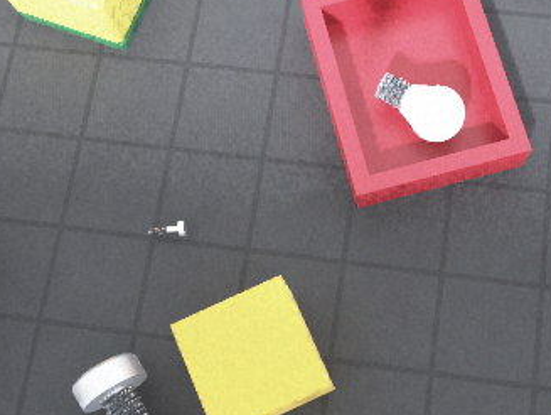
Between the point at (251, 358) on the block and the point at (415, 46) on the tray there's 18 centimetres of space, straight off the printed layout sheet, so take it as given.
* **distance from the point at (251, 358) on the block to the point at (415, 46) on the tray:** 18 centimetres.
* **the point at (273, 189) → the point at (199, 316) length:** 9 centimetres.
